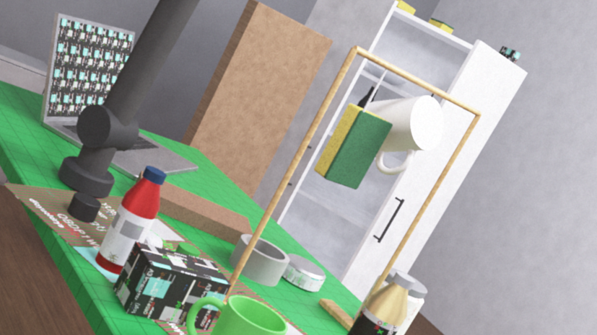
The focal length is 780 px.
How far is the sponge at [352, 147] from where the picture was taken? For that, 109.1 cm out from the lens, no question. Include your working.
Distance from the camera ≈ 109.1 cm, as given
There's nothing to calculate: the depth is 109.1 cm.
